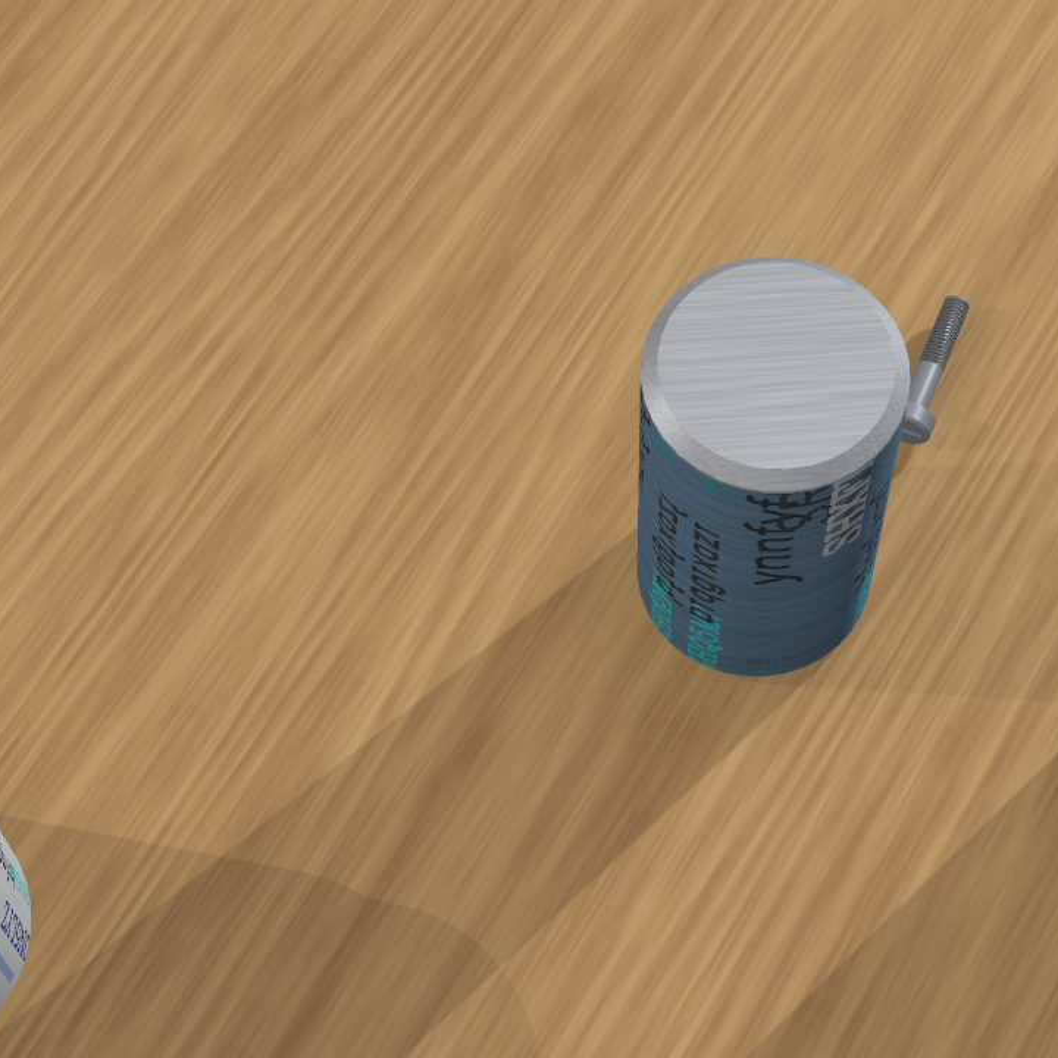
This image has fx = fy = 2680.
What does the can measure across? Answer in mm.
63 millimeters
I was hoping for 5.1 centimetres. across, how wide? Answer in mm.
63 millimeters
